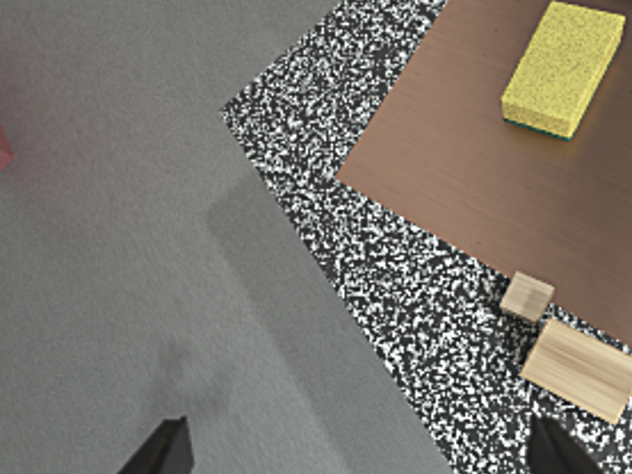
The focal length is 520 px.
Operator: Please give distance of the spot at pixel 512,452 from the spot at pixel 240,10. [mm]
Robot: 1364 mm.
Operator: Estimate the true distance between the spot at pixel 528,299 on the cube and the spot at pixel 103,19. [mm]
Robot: 1663 mm.
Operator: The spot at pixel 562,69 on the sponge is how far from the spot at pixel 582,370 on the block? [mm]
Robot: 226 mm.
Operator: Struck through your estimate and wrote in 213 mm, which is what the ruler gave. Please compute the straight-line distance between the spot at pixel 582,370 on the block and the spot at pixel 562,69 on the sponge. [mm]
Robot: 213 mm.
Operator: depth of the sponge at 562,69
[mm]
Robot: 371 mm.
